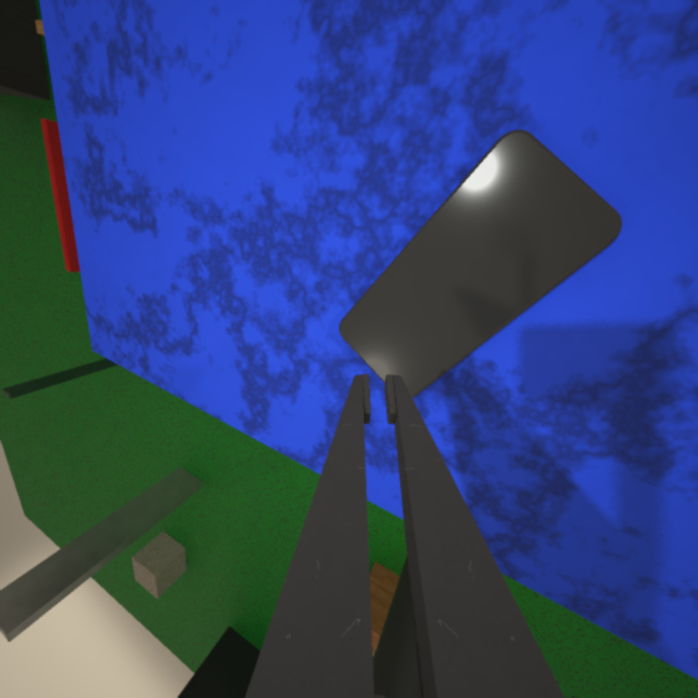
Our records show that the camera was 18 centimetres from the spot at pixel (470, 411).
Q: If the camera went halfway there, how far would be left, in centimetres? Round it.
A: 9 centimetres
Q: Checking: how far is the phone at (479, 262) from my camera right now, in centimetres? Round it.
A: 15 centimetres
